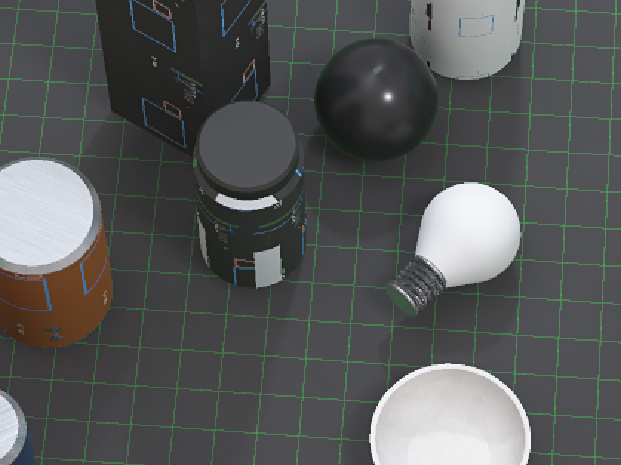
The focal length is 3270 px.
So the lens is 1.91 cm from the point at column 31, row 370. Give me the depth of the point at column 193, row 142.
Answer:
1.95 meters.
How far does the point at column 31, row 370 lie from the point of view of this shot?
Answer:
About 1.91 meters, going by the photo. Is 1.91 cm a typo?
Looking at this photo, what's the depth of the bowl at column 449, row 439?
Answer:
1.89 meters.
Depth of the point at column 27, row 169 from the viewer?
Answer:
1.85 meters.
